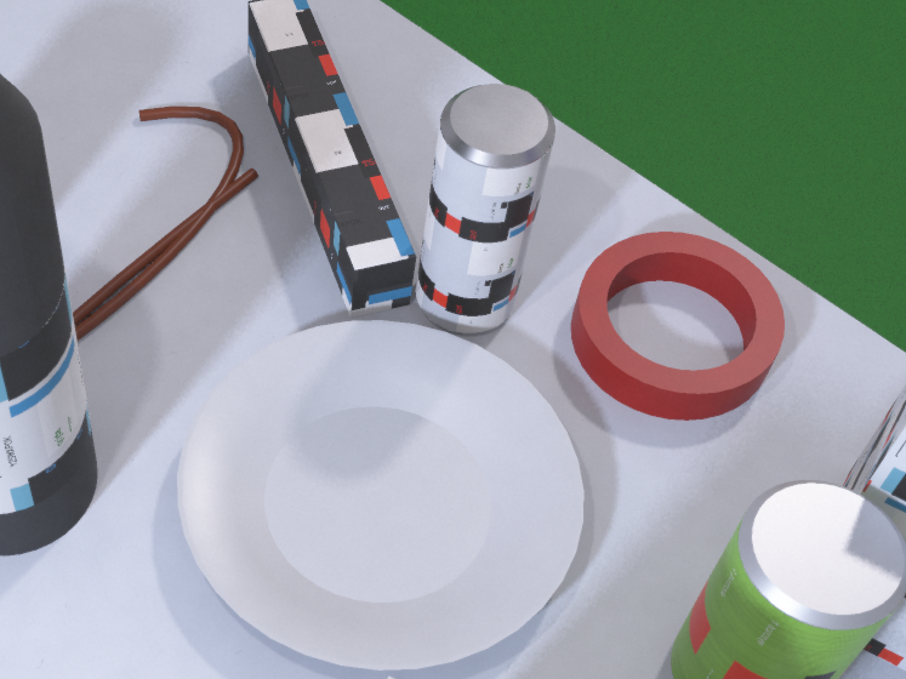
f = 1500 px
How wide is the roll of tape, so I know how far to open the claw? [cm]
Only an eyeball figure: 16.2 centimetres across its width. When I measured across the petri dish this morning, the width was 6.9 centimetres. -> Around 10.2 centimetres, I'd say.
